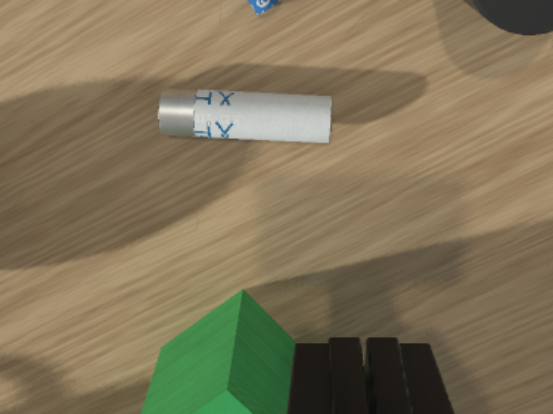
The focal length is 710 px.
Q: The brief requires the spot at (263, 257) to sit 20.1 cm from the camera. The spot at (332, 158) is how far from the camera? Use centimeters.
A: about 29.2 cm
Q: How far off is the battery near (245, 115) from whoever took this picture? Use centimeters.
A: about 26.7 cm
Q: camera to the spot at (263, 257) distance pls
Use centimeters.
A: about 31.3 cm
